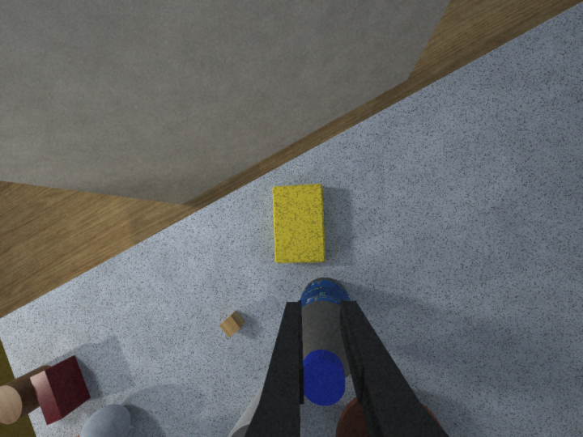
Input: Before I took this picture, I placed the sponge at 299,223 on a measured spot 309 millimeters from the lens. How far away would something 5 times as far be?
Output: 1545 millimeters.
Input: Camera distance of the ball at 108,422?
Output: About 327 millimeters.
